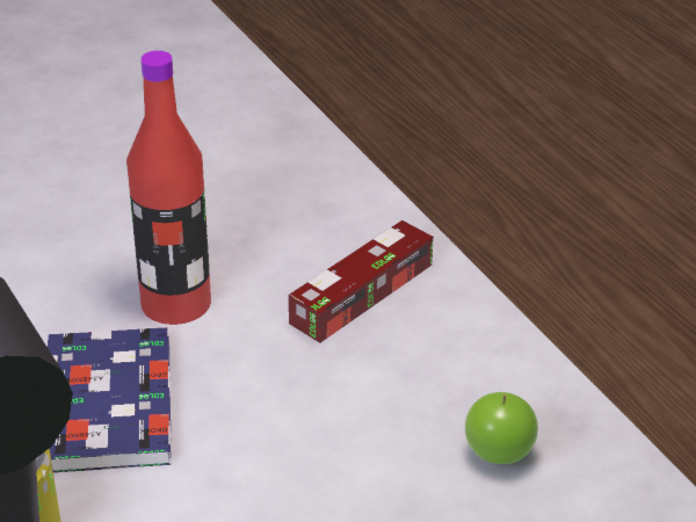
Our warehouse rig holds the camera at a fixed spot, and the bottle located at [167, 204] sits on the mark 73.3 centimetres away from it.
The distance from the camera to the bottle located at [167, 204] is 73.3 centimetres.
